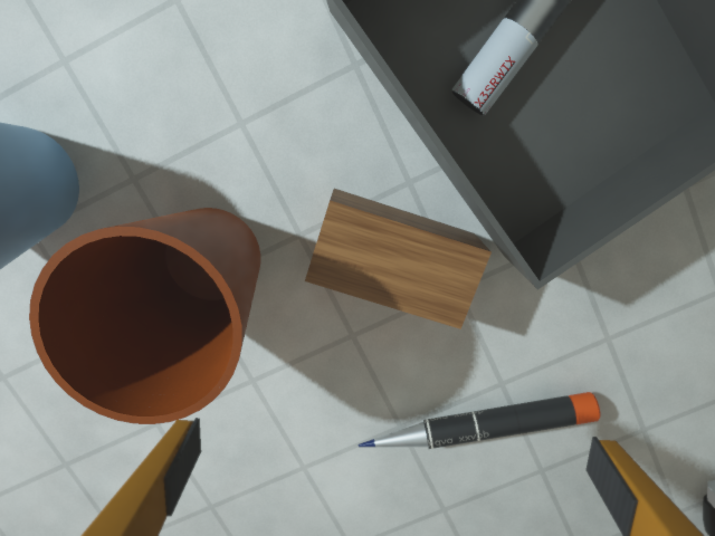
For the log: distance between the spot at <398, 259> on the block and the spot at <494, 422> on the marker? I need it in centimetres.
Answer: 10.8
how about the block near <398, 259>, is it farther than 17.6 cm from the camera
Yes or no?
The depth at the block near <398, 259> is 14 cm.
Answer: no
